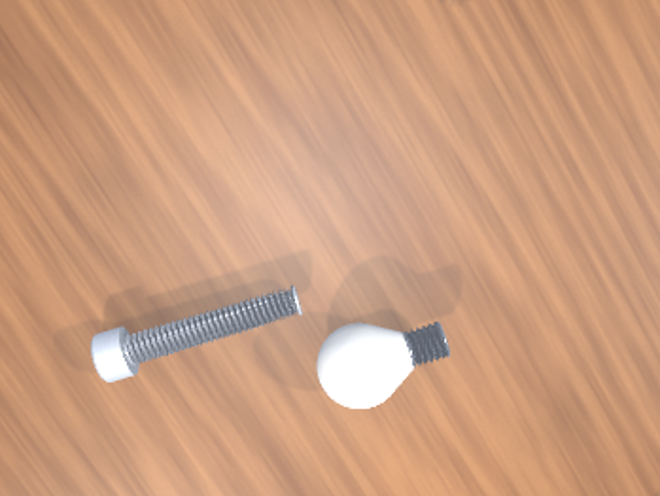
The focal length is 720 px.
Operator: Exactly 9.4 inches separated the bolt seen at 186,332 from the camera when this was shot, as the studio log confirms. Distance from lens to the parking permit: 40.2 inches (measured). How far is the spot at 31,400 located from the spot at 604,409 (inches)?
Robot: 8.2 inches.
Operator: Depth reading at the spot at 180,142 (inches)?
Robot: 9.6 inches.
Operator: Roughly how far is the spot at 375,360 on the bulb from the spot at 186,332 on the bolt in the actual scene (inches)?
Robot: 2.5 inches.
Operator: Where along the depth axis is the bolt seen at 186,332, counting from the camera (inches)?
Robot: 9.4 inches.
